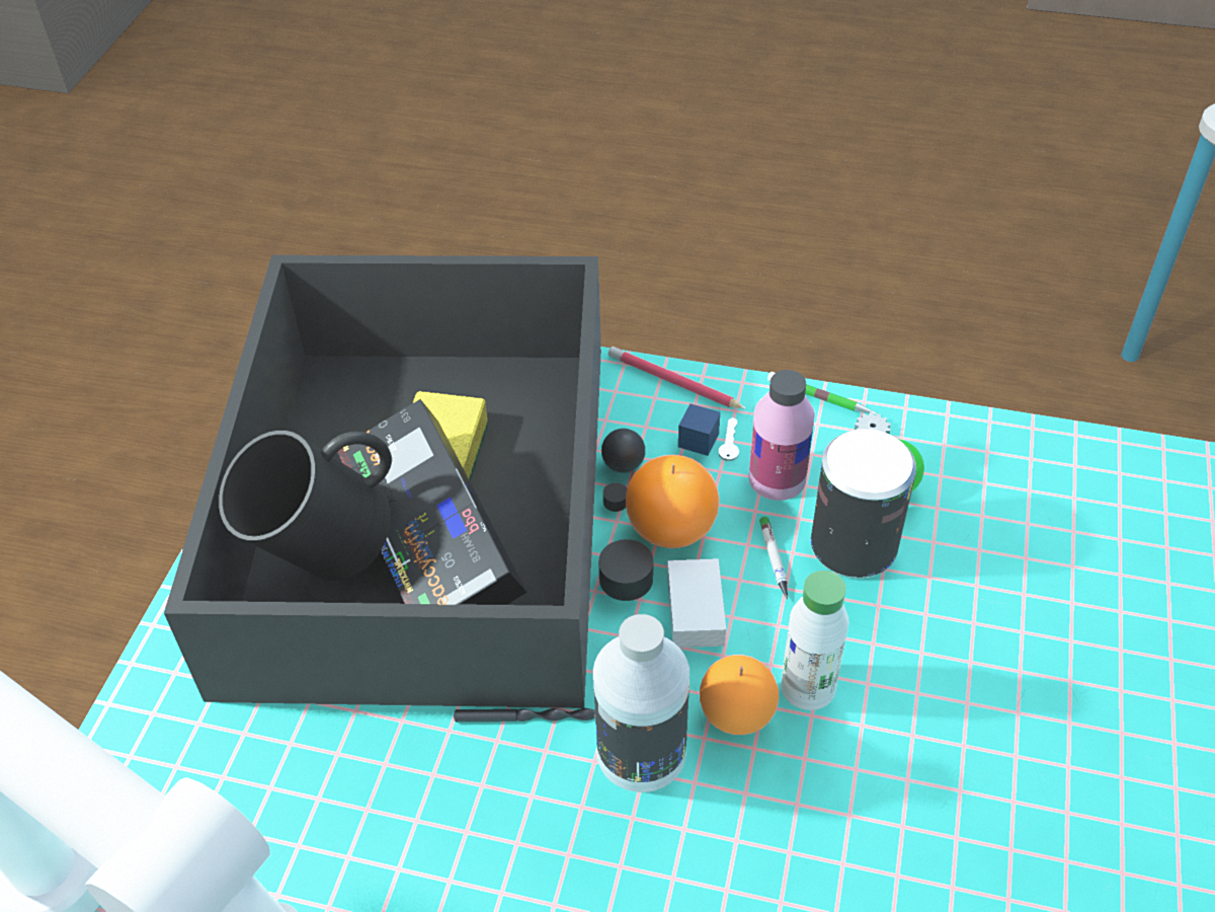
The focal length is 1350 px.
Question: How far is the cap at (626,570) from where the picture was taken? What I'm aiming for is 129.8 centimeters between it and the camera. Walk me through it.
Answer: Physical size ≈ 4.4 cm
Opposite edges: (598, 570), (652, 570)
Size in the image = 652 − 598 = 54 px
Distance = focal length × physical size / size in the image = 1350 × 4.4 / 54 = 110.0 cm
